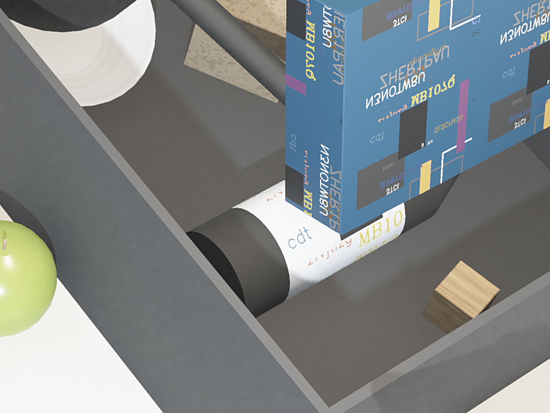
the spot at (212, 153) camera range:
1.5 m
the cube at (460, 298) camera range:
1.4 m
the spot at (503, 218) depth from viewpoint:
1.5 m
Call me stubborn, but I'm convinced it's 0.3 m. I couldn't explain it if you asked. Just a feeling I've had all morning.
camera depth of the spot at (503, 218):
1.5 m
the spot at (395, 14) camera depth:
1.3 m
